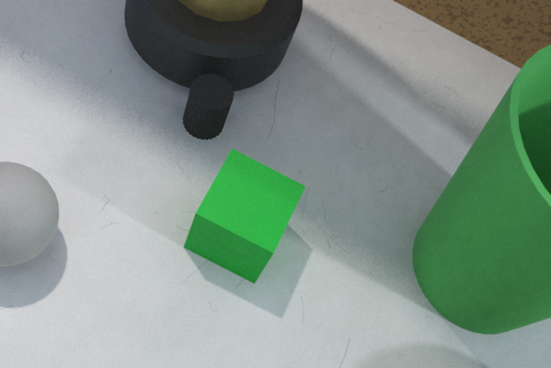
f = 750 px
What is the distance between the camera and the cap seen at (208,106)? 32.5 centimetres
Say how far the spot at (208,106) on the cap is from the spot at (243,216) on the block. 5.8 centimetres
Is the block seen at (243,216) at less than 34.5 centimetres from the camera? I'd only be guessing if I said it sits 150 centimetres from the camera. Yes
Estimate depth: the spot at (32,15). 35.5 centimetres
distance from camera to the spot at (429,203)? 36.1 centimetres
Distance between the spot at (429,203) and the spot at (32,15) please 21 centimetres
